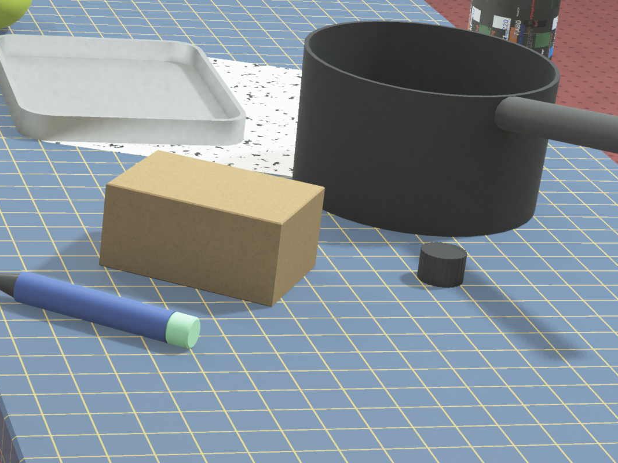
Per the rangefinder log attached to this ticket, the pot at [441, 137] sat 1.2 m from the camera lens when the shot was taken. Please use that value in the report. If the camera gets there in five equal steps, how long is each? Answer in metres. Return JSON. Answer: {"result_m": 0.24}
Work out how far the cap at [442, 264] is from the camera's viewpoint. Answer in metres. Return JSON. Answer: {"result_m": 1.15}
